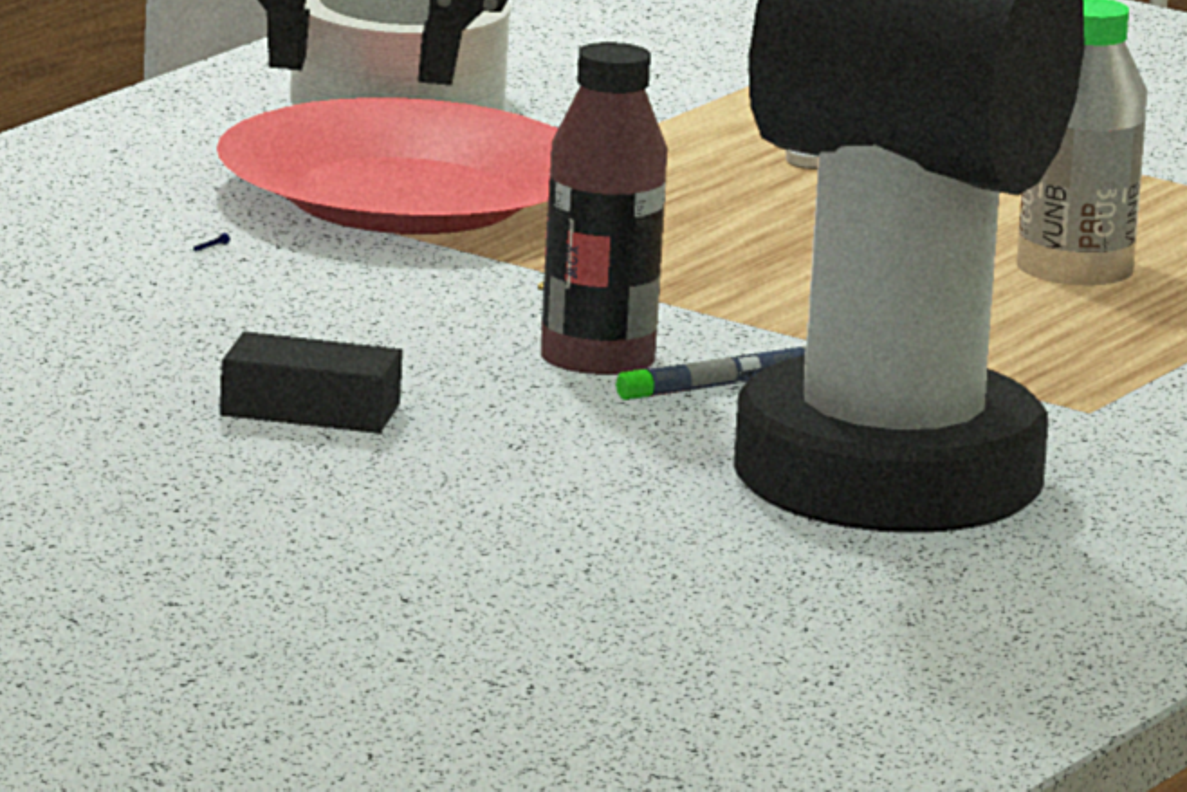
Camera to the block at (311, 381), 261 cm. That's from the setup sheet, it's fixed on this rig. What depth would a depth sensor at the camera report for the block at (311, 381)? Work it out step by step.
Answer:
Depth: about 261.0 cm (given)
So the depth is 261.0 cm.
